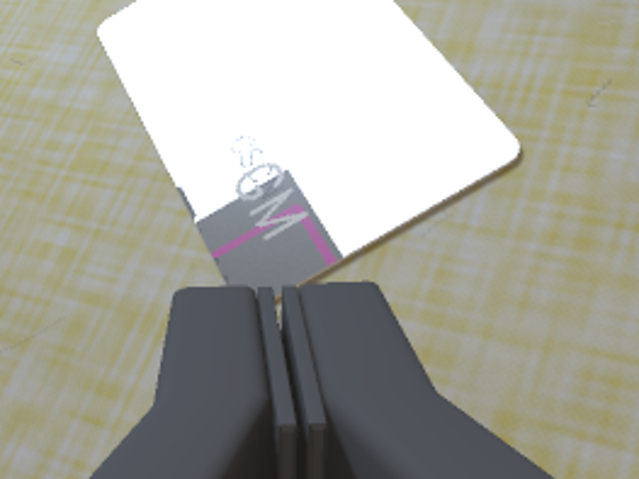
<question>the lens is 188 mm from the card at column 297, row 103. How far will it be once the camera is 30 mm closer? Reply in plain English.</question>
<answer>Going by the figure you gave, it's 158 mm.</answer>
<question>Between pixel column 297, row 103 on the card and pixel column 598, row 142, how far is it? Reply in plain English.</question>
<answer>Straight line: 54 mm.</answer>
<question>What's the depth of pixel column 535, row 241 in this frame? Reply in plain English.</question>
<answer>It's 161 mm away.</answer>
